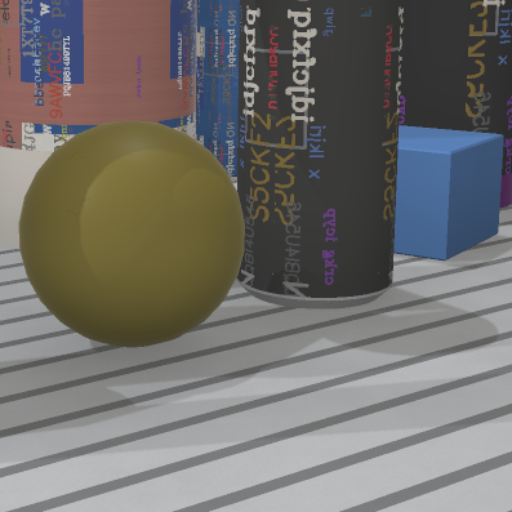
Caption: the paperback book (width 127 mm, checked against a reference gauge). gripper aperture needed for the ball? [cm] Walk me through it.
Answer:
Distance ≈ 35.2 cm
Edges: (19, 233), (244, 233)
Span in pixels = 244 - 19 = 225 px
Focal length ≈ 1230 px
Actual span = distance × span in pixels / focal length = 35.2 × 225 / 1230 = 6.4 cm
